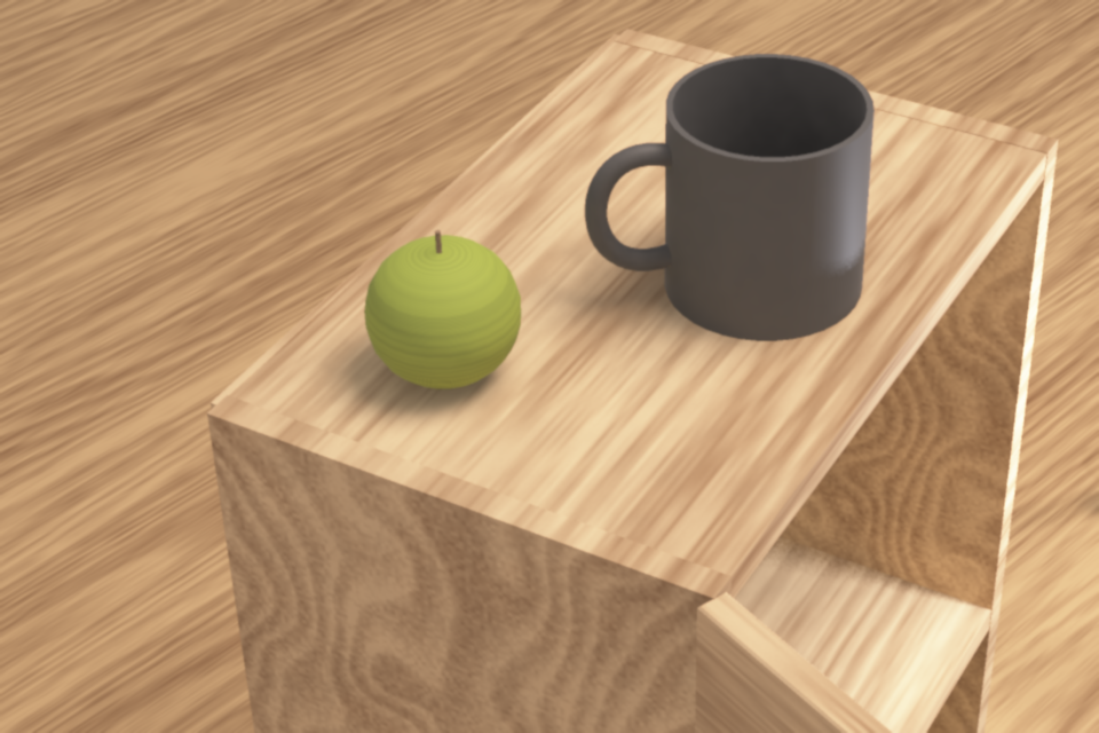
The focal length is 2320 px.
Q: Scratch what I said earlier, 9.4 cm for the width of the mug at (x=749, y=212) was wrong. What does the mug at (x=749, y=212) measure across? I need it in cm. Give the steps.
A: Depth ≈ 97.4 cm
Edges: (590, 185), (866, 204)
Size in pixels = √((866 − 590)² + (204 − 185)²) = 277 px
True size = depth × size in pixels / focal length = 97.4 × 277 / 2320 = 11.6 cm
